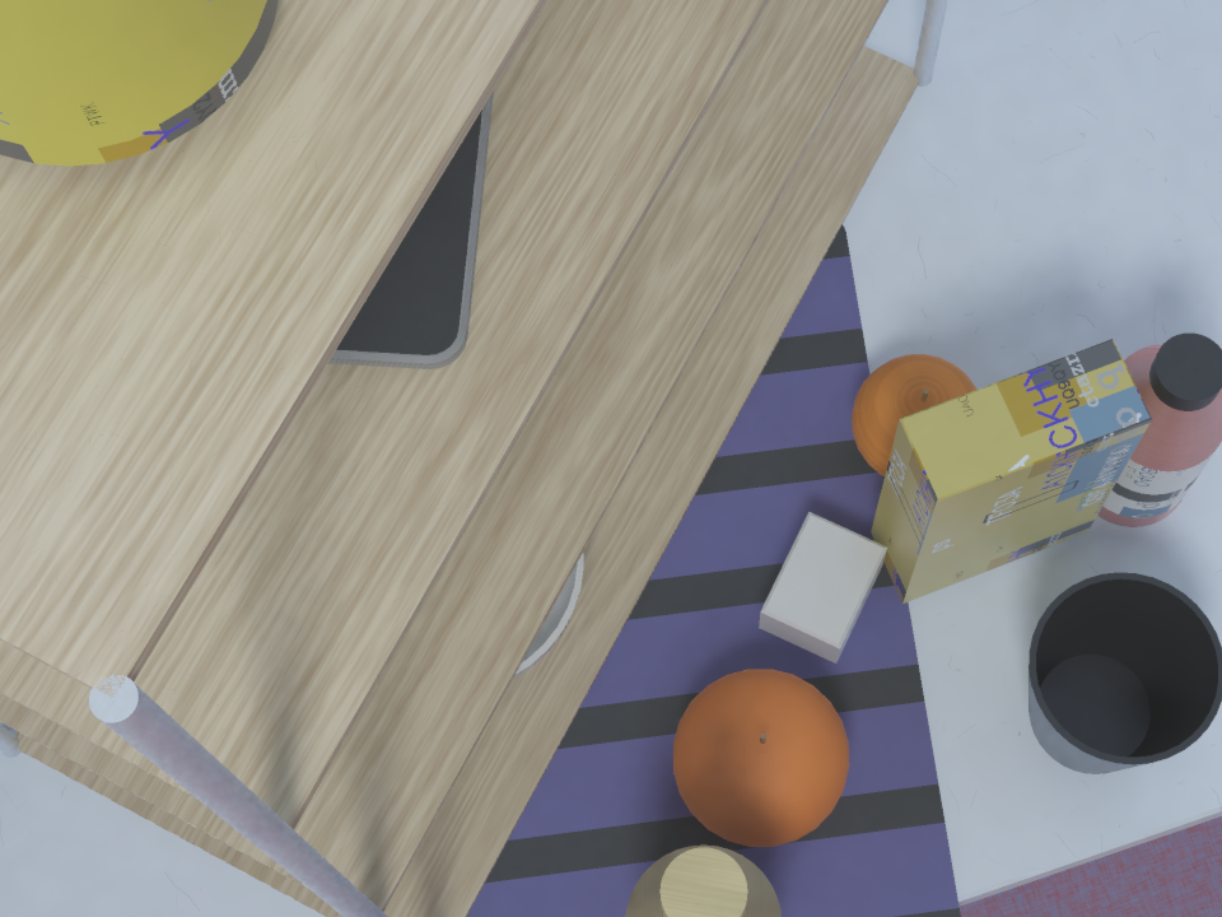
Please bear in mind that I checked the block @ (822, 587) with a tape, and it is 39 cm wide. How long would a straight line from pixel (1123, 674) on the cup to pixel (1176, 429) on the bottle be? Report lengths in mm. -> 136 mm.
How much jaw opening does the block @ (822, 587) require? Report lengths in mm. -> I think there's been a mix-up: it looks like 39 mm, not 39 cm.
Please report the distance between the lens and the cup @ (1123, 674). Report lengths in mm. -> 1021 mm.
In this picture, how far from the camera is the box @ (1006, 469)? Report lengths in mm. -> 887 mm.
